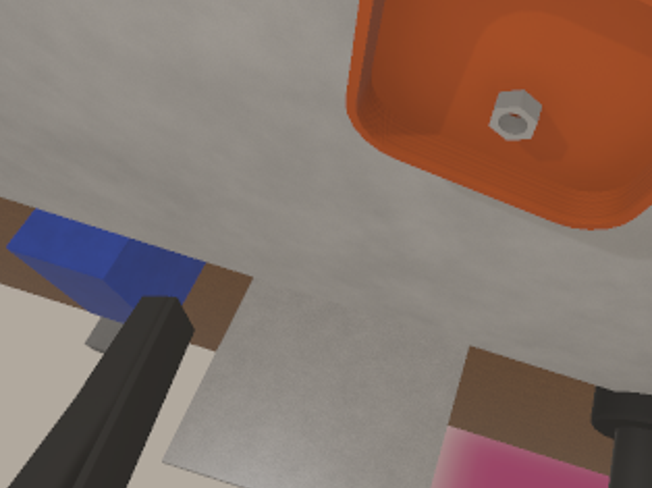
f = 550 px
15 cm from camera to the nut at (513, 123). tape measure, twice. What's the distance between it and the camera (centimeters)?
15

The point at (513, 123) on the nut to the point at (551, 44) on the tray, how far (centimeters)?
2.8

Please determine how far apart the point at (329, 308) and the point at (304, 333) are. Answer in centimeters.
8.3

